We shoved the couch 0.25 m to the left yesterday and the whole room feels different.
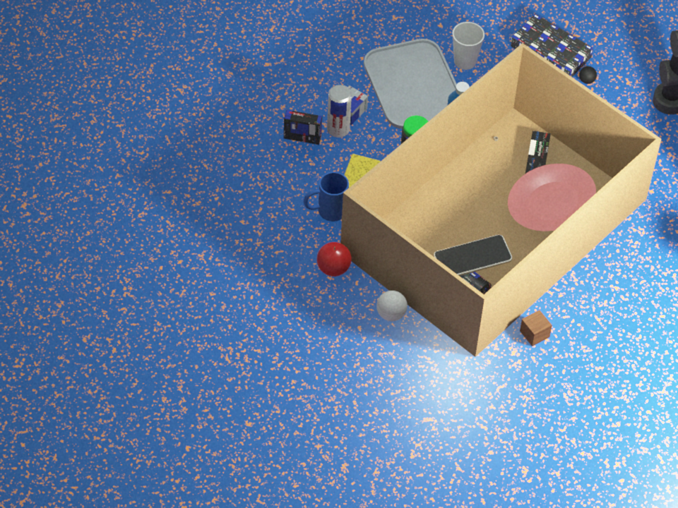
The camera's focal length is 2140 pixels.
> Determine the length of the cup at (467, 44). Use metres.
0.11 m
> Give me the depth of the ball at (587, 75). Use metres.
5.06 m
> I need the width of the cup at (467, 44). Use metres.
0.06 m
